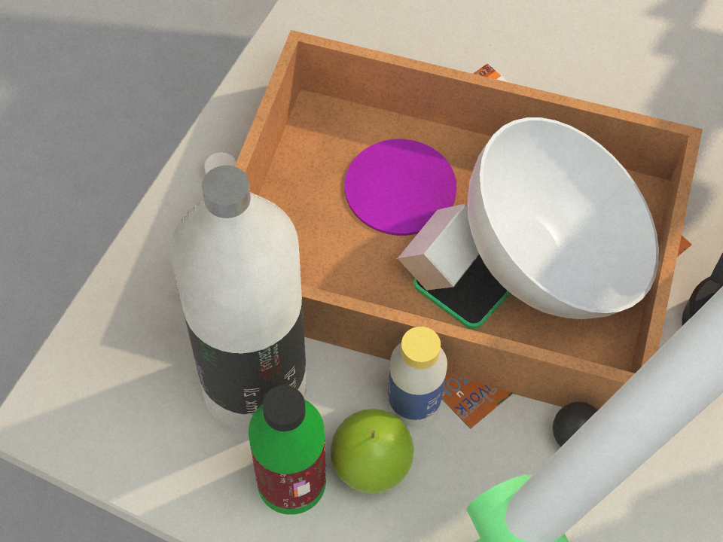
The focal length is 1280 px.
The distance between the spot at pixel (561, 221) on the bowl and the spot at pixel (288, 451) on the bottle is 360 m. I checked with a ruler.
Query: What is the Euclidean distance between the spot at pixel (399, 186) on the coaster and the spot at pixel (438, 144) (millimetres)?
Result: Roughly 62 mm in a straight line.
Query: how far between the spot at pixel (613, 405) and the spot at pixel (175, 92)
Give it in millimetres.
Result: approx 1540 mm
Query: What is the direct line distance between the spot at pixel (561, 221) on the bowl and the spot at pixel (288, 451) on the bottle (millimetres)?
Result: That 360 m doesn't fit this picture. I'd estimate 360 mm.
